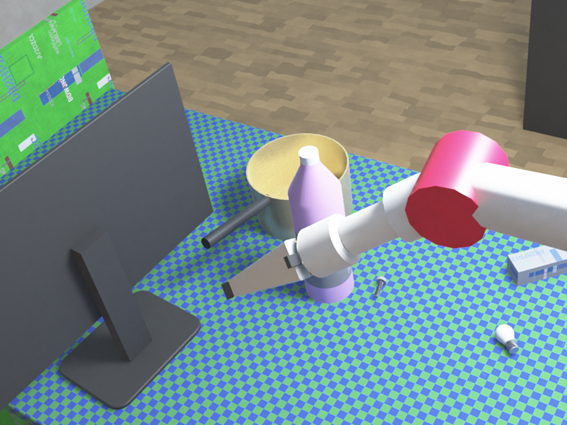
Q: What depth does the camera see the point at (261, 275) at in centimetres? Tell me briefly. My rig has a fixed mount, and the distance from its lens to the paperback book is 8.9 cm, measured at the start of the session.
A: Depth: 90.7 cm.
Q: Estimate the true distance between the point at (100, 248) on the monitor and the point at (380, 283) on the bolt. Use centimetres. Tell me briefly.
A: It's about 49.9 cm.
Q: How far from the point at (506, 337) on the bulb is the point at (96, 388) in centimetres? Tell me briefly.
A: About 68.5 cm, straight-line.
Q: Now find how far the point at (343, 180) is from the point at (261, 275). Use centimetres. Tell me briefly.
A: Approximately 60.8 cm.
